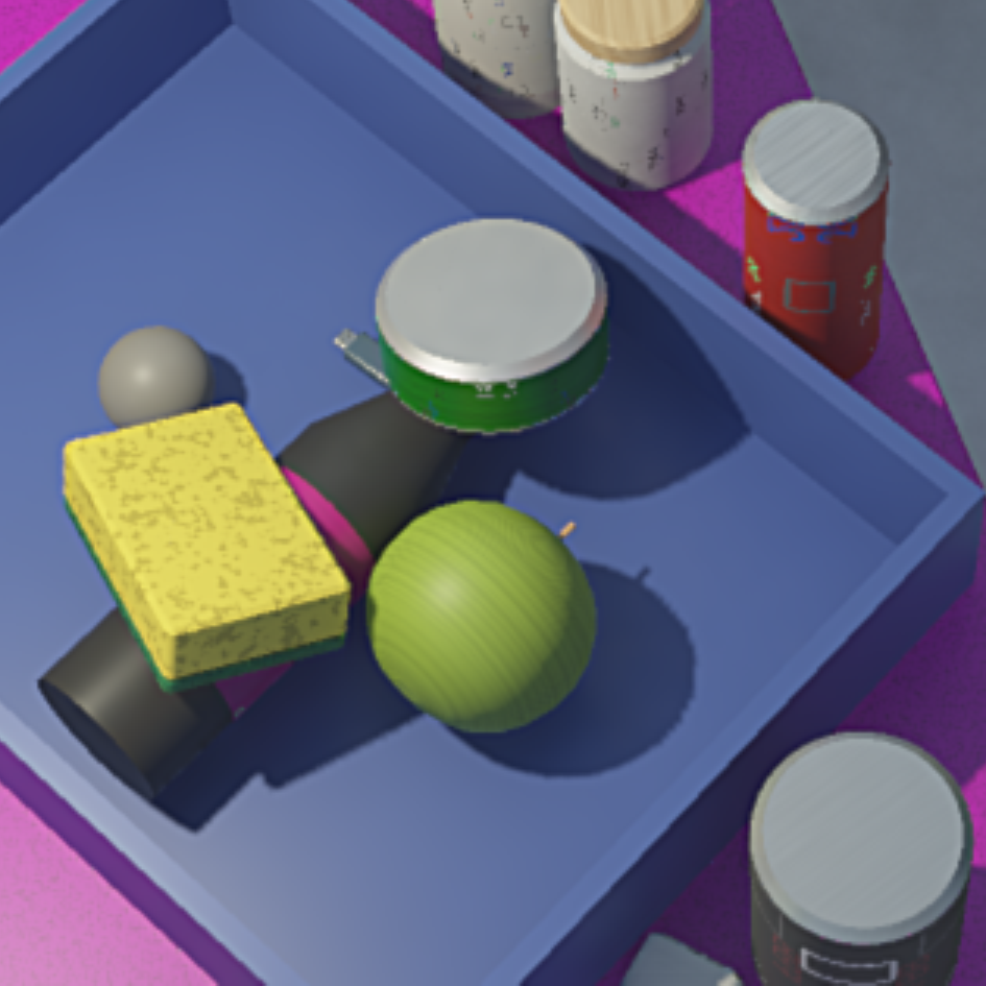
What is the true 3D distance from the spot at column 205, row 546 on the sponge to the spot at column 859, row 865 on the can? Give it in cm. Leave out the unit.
26.2
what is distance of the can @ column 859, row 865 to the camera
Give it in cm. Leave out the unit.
115.4
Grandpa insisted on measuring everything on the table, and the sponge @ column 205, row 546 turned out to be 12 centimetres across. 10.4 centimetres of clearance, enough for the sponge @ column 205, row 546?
No.
